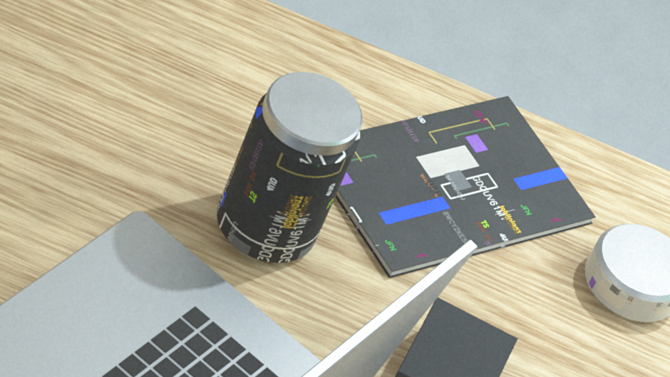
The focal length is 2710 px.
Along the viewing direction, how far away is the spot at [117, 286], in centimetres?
212 cm.

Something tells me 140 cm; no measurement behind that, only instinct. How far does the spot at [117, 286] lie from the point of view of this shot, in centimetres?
212 cm.

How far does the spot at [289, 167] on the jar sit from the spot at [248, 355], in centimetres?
15 cm.

